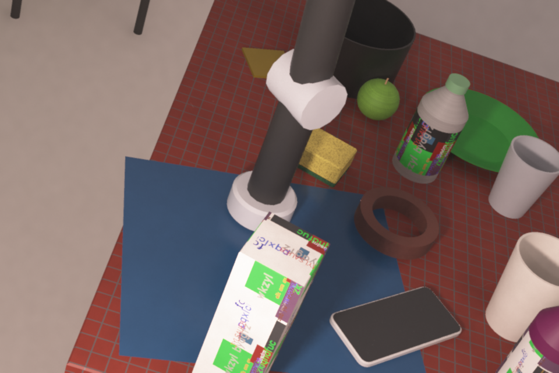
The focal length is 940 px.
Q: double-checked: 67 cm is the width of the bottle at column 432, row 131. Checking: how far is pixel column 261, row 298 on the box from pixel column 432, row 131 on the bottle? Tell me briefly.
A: Roughly 506 millimeters.
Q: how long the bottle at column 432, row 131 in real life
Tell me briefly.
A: About 165 millimeters.
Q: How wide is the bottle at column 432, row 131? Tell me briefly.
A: That 67 cm doesn't fit this picture. I'd estimate 67 millimeters.
